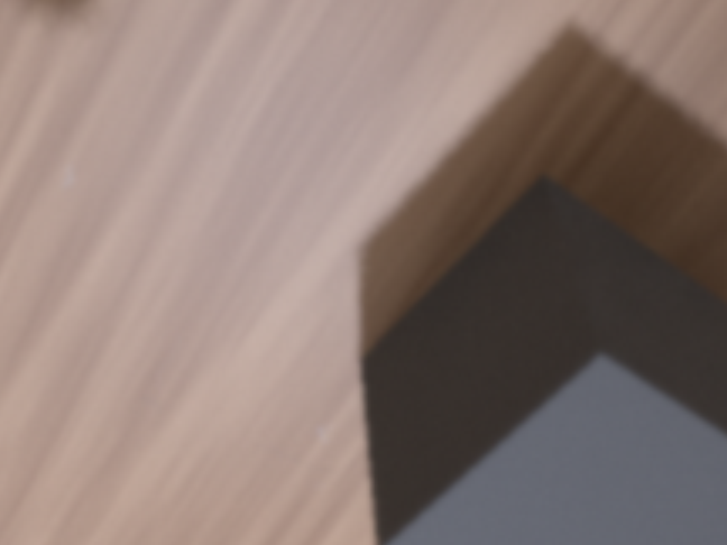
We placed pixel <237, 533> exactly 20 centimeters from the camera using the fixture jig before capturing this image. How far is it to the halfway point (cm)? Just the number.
10
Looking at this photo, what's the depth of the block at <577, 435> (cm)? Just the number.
14.4
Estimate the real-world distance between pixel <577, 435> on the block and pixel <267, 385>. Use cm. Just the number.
5.4
